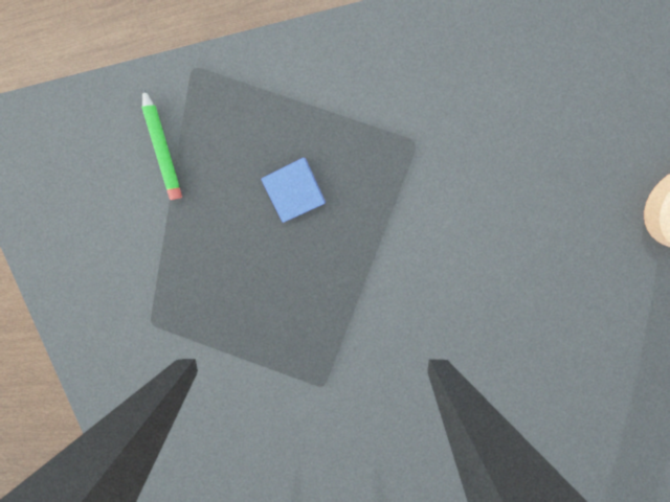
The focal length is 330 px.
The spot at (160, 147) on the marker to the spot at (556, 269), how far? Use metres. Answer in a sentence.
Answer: As the crow flies, the spot at (160, 147) on the marker to the spot at (556, 269) is 0.48 m.
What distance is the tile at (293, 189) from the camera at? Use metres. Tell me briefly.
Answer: The depth of the tile at (293, 189) is 0.376 m.
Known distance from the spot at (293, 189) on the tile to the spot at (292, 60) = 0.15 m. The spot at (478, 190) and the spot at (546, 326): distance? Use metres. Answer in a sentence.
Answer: From the spot at (478, 190) to the spot at (546, 326) it is 0.206 m.
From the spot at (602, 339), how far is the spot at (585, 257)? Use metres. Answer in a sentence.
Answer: Taking depth into account, the spot at (602, 339) and the spot at (585, 257) are 0.118 m apart.
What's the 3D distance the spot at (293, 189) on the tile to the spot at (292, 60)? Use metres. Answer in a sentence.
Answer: From the spot at (293, 189) on the tile to the spot at (292, 60) it is 0.15 m.
